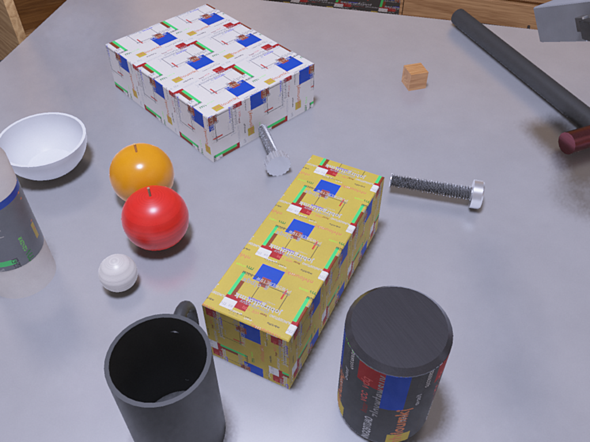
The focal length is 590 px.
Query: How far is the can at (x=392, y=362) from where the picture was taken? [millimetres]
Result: 385
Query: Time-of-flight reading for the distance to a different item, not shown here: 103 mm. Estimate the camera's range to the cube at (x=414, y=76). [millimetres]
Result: 778
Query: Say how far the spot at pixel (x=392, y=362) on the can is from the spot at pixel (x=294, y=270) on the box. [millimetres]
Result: 129
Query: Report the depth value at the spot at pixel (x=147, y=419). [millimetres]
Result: 376
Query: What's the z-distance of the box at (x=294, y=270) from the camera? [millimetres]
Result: 484
